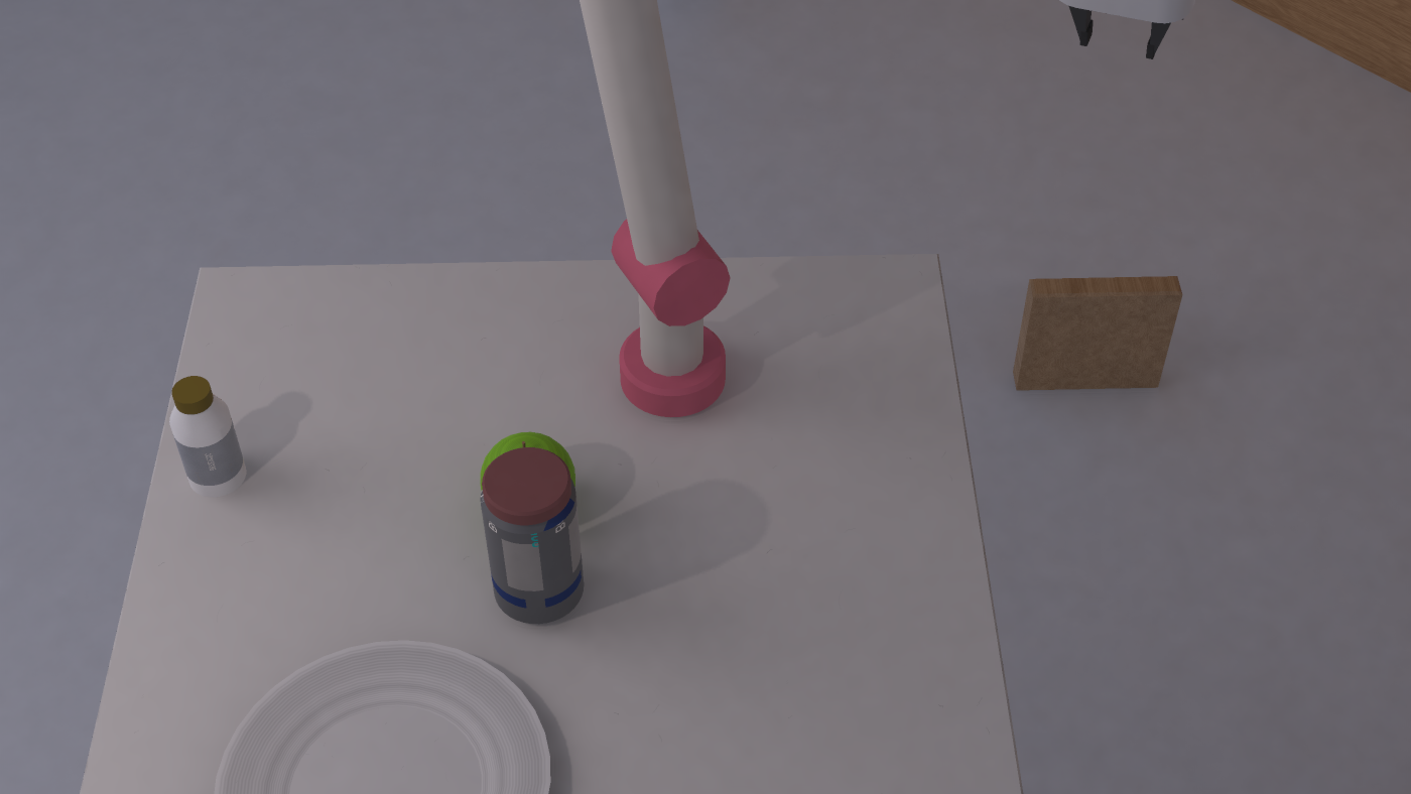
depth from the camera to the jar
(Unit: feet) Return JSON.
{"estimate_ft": 4.4}

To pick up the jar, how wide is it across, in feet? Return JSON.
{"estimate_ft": 0.2}

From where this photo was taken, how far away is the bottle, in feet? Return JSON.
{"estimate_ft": 4.8}

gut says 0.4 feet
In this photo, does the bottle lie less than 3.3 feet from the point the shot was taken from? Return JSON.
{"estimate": false}

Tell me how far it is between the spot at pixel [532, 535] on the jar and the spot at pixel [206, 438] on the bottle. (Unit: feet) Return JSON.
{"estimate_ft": 1}

